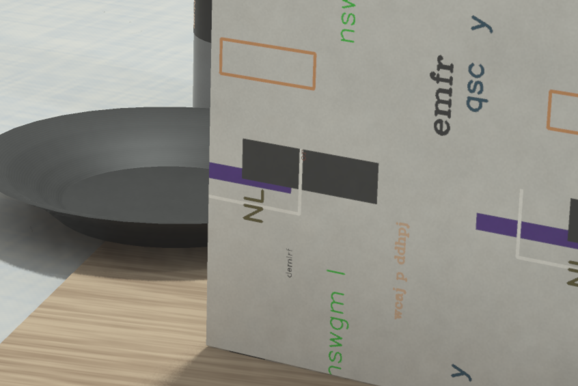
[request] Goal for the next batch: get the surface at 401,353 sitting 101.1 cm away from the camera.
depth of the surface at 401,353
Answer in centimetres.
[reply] 65.3 cm
